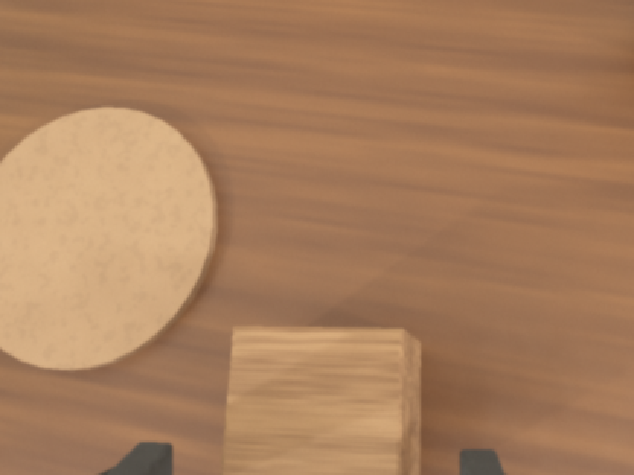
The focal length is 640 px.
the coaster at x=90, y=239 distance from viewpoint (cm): 21.5
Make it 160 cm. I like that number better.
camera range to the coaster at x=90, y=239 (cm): 21.5
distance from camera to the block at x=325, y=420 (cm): 14.4
